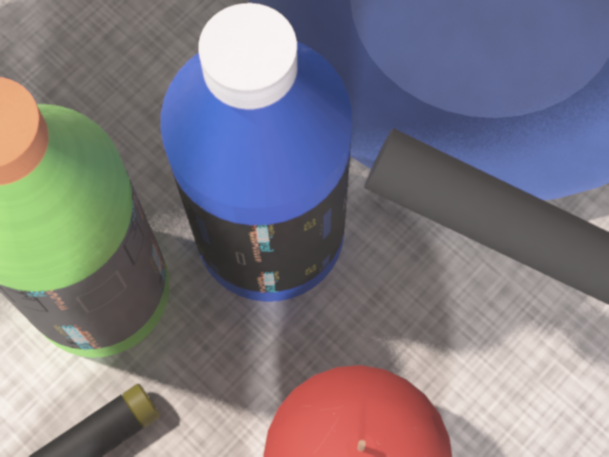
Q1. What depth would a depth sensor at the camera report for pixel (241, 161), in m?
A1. 0.357 m

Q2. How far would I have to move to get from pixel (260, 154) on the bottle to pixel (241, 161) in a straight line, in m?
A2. 0.007 m

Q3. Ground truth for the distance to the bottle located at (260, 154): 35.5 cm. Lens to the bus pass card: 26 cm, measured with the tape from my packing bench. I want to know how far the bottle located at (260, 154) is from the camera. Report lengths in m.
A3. 0.355 m

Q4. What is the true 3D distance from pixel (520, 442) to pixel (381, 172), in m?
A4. 0.17 m

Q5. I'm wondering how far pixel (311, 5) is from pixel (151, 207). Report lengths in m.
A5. 0.124 m

